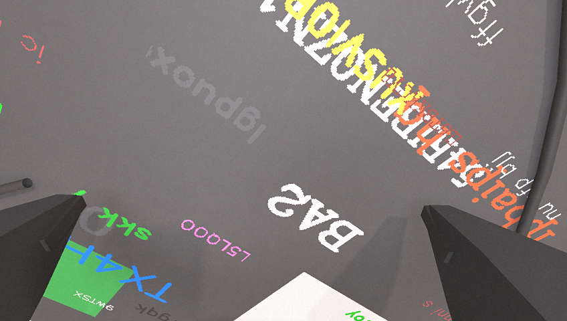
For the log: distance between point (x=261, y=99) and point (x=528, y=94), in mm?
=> 73 mm
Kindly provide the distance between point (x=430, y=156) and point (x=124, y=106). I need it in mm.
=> 95 mm
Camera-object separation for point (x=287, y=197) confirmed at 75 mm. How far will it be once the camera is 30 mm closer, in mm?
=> 45 mm
